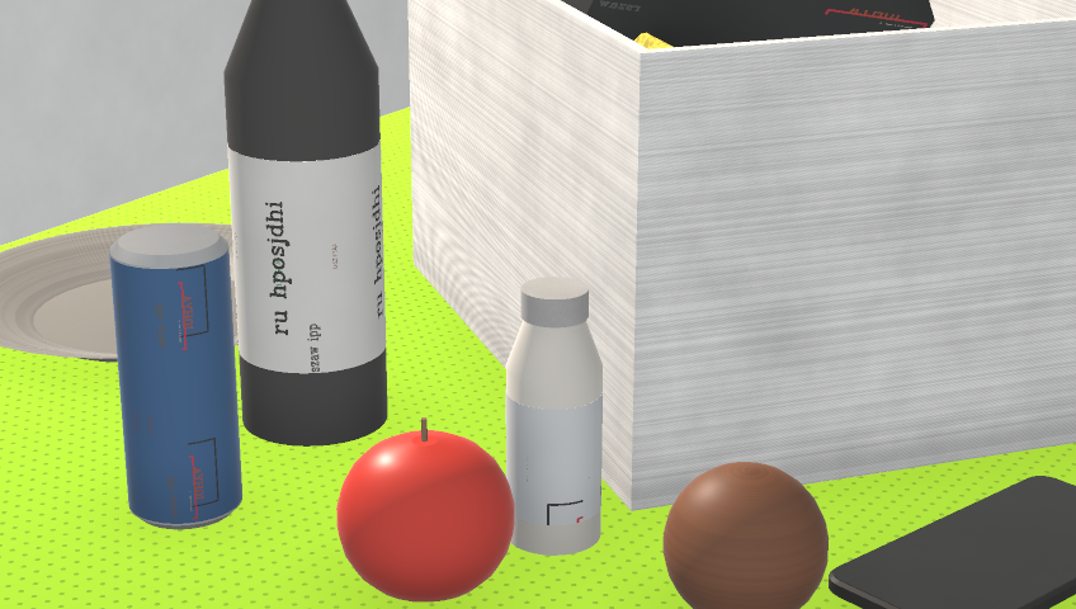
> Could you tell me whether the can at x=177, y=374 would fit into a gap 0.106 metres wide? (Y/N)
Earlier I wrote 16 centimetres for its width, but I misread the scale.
Y
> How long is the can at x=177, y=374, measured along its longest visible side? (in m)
0.14 metres
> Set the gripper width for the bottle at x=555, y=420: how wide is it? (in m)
0.042 metres
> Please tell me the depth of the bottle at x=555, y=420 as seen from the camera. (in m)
0.86 metres
